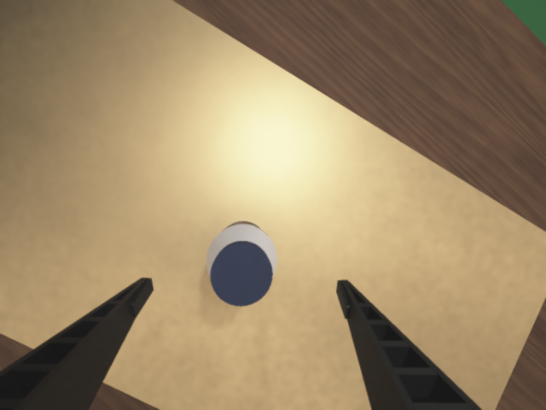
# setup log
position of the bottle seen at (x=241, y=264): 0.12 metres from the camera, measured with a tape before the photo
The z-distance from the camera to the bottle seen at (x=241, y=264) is 0.12 metres.
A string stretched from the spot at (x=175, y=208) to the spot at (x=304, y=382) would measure 0.2 metres.
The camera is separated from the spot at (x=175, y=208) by 0.23 metres.
